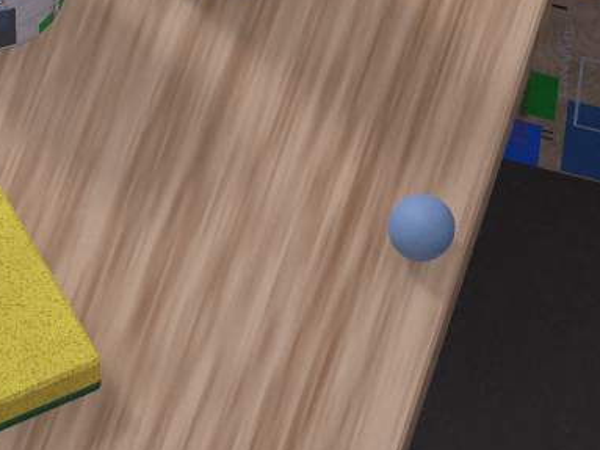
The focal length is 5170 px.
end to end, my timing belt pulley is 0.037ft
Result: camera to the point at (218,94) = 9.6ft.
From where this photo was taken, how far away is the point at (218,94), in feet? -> 9.6ft, going by the figure you gave.
